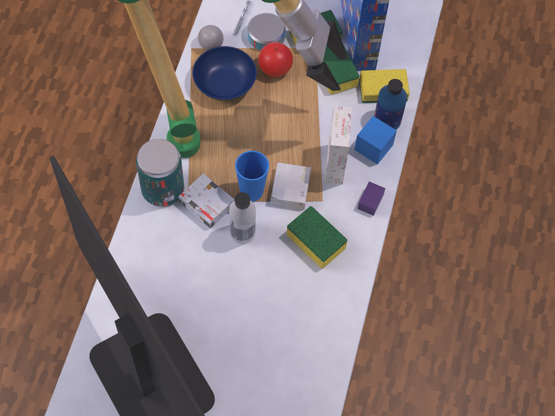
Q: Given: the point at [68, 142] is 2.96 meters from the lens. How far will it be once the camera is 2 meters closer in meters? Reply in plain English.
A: It works out to 0.96 meters.
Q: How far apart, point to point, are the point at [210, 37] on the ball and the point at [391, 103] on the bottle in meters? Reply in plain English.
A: I get 0.43 meters.
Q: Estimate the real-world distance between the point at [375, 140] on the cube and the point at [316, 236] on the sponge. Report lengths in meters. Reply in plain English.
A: Straight line: 0.25 meters.
